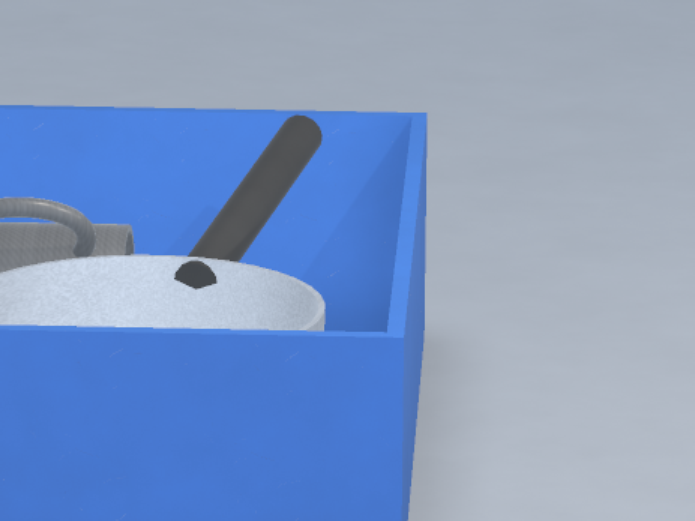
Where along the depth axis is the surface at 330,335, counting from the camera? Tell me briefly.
The surface at 330,335 has a depth from the camera of 1.91 m.

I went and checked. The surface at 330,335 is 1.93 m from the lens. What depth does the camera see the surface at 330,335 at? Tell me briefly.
The camera sees the surface at 330,335 at a depth of 1.93 m.

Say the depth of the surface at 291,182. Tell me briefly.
Measured from the camera, the surface at 291,182 is 2.23 m away.

